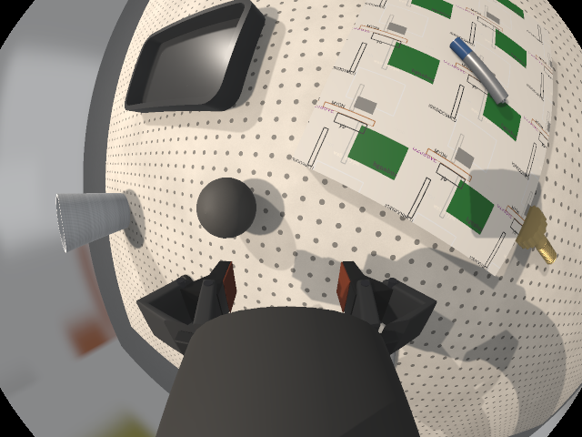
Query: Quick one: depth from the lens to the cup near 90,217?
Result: 17.6 cm.
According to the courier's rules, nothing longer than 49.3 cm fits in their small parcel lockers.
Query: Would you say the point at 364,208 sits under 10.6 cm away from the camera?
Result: No.
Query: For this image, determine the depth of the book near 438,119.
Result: 8.5 cm.
